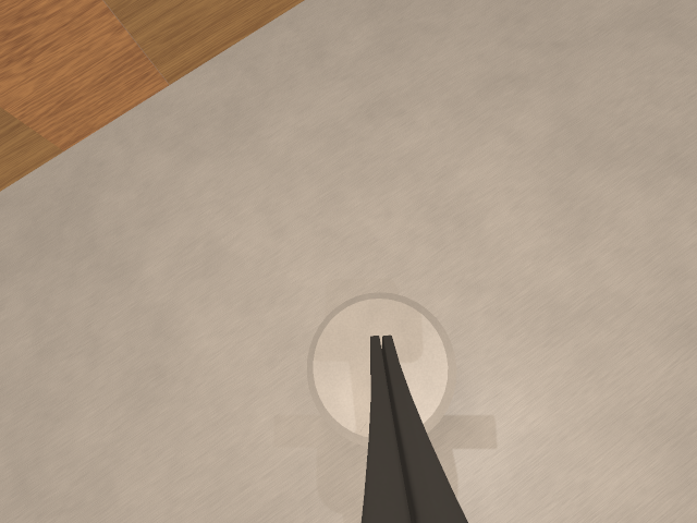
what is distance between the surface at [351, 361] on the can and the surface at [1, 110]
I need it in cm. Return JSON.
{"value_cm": 265}

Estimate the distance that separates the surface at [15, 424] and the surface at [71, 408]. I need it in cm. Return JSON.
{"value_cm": 5.2}

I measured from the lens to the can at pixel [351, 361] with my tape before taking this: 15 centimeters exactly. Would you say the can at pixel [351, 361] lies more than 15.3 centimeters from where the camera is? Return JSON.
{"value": false}

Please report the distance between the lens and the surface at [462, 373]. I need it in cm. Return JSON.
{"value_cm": 25.1}

